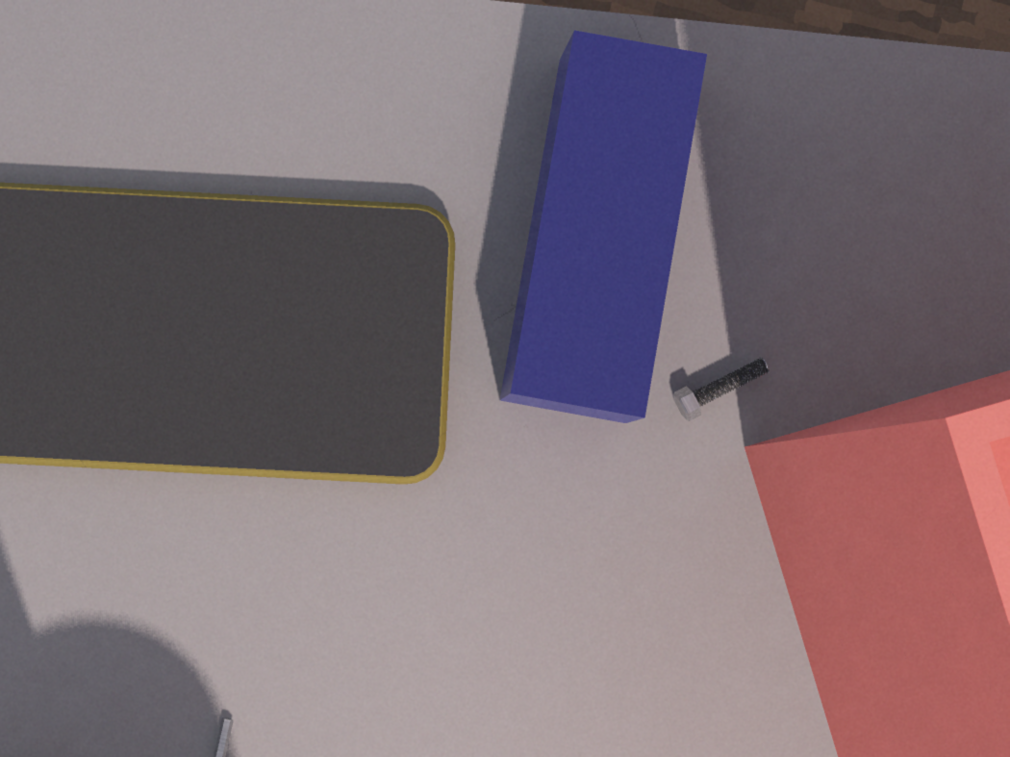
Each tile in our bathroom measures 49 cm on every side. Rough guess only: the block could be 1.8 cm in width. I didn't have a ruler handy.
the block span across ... 3.8 cm.
